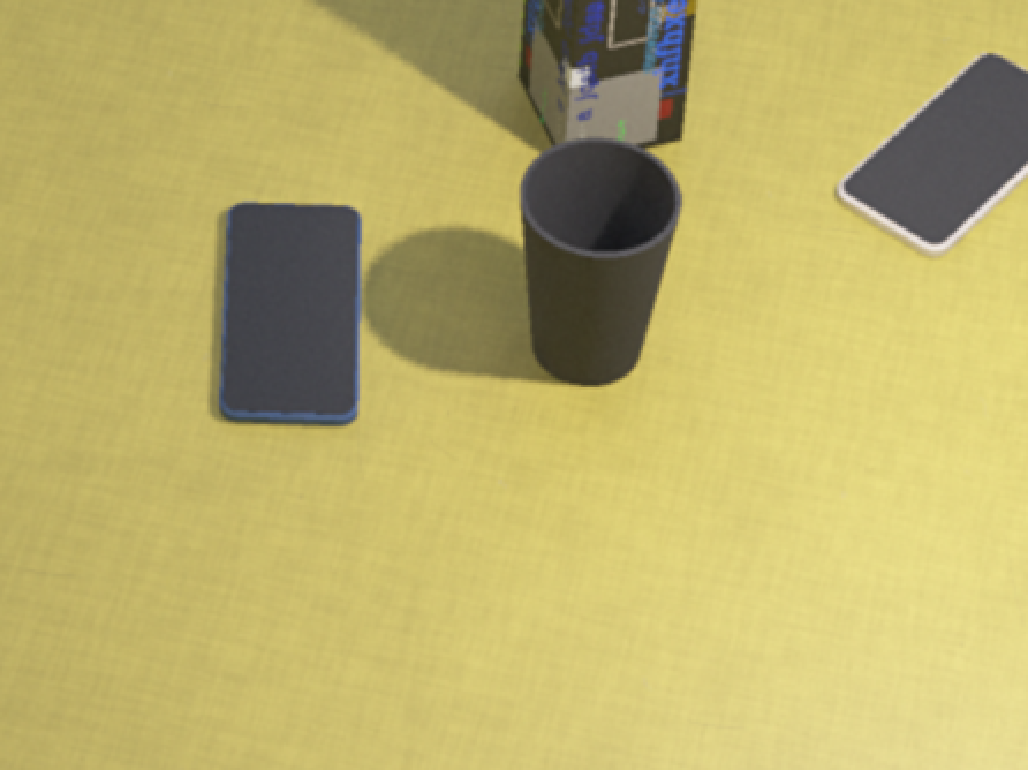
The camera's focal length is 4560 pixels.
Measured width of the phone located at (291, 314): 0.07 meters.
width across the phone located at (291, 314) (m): 0.07
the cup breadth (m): 0.07
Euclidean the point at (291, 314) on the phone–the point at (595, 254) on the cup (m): 0.19
